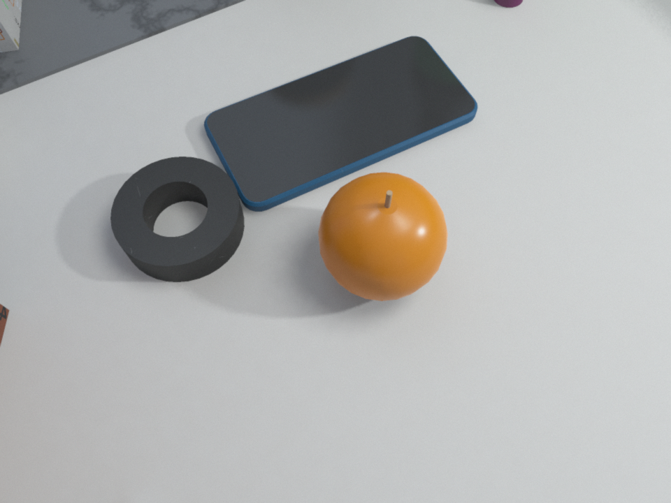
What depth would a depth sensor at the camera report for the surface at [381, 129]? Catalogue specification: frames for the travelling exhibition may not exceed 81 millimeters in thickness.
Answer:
316 millimeters
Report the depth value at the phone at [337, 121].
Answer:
318 millimeters
